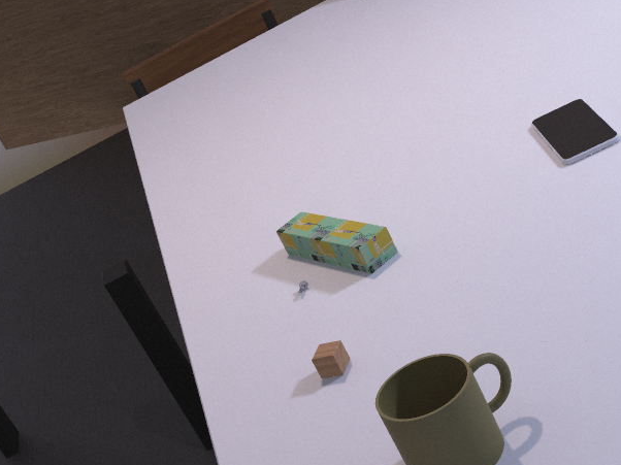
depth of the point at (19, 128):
632.6 centimetres
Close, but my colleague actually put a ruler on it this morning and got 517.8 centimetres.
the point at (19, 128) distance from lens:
517.8 centimetres
